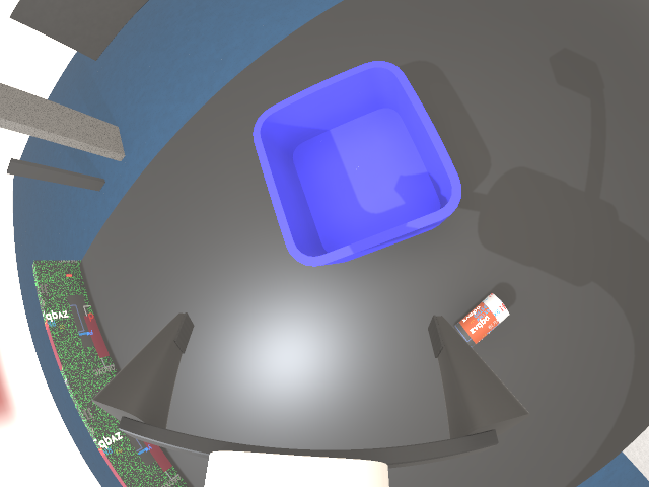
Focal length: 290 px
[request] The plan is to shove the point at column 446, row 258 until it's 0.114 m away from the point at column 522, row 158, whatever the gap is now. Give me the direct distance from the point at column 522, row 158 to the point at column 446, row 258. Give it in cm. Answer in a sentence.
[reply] They're about 12.7cm apart.
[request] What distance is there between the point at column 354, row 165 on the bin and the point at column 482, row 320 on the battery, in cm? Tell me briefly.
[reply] Looks like 18.3cm.
